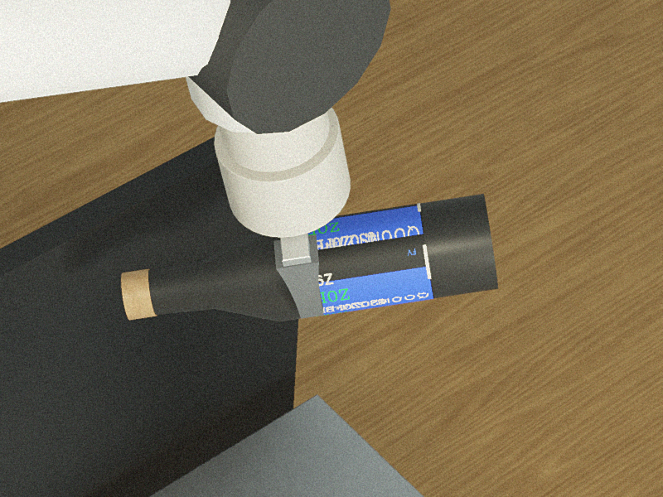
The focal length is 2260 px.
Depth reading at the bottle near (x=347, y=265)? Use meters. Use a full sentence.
Measured from the camera, the bottle near (x=347, y=265) is 1.38 m away.
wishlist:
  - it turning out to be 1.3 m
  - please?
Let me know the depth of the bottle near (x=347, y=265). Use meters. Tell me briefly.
The scene depth at the bottle near (x=347, y=265) is 1.38 m.
